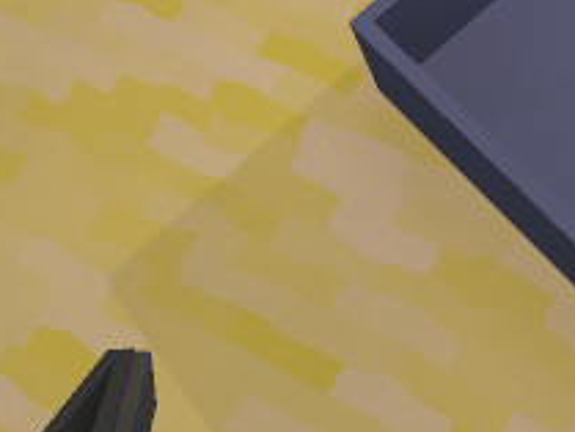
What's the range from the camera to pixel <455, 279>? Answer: 258 mm.
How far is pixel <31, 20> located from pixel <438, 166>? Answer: 145 mm.
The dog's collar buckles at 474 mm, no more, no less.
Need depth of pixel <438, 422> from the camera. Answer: 248 mm.
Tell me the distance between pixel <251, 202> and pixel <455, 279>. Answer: 62 mm.
